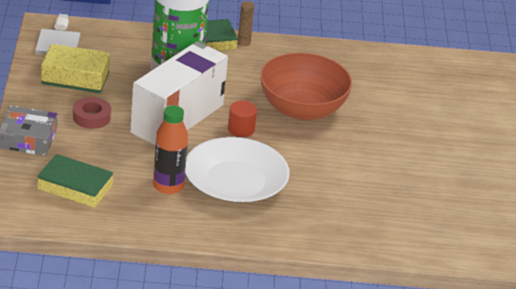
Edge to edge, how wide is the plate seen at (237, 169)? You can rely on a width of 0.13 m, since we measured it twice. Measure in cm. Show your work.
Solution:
Actual size = 13.0 cm (as stated)
There's nothing to calculate: the width is 13.0 cm.
